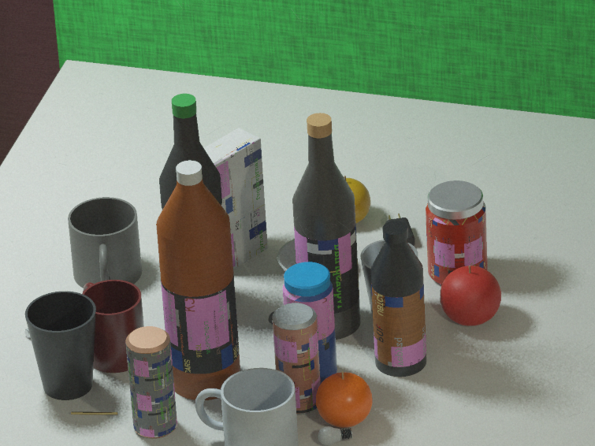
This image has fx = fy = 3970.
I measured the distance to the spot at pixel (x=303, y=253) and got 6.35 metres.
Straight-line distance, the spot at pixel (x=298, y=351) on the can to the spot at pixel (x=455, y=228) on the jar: 0.41 metres.
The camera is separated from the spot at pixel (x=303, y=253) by 6.35 metres.
